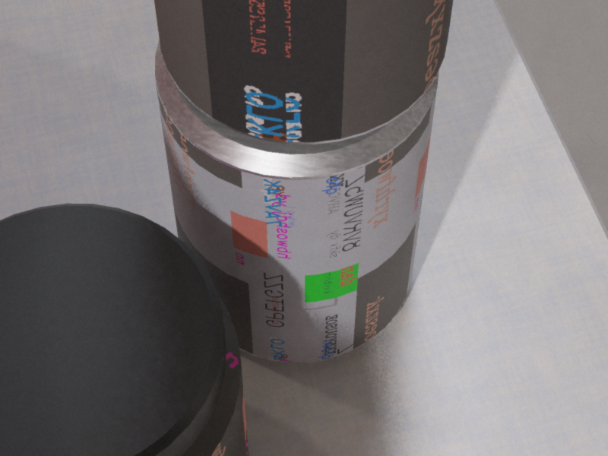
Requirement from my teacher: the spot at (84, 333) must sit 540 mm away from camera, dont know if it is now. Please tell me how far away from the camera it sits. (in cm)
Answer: 32.9 cm
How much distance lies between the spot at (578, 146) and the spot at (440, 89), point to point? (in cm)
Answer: 109.5 cm
